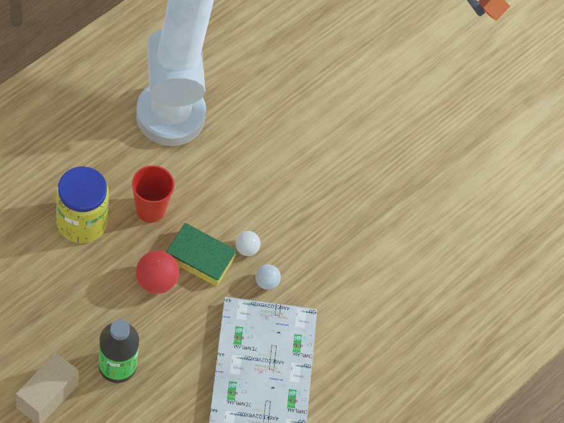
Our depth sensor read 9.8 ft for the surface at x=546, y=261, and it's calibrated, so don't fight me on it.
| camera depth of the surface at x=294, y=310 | 9.4 ft |
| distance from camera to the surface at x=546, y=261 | 9.8 ft |
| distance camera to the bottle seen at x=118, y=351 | 8.8 ft |
